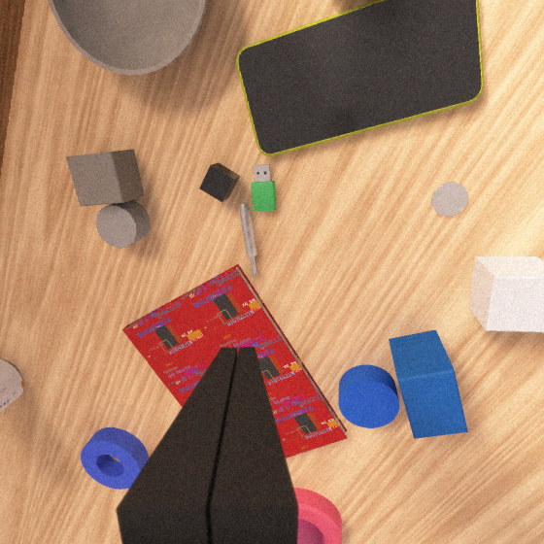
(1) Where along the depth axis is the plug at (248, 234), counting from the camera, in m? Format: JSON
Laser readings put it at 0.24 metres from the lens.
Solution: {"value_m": 0.24}
